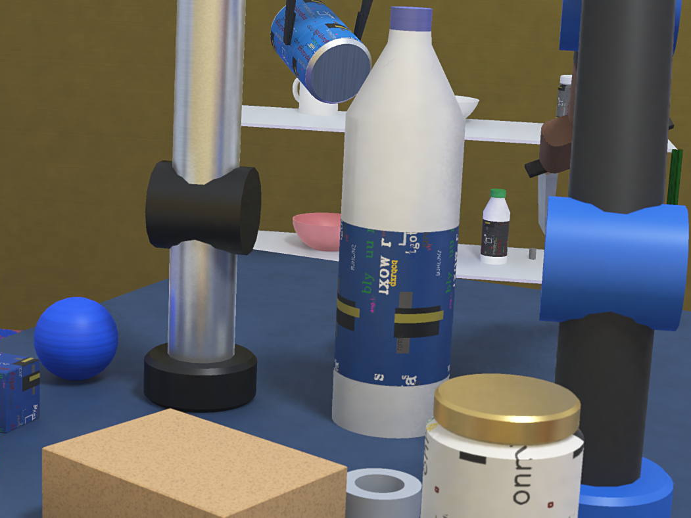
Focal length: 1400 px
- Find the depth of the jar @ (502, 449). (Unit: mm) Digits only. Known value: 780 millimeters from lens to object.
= 780
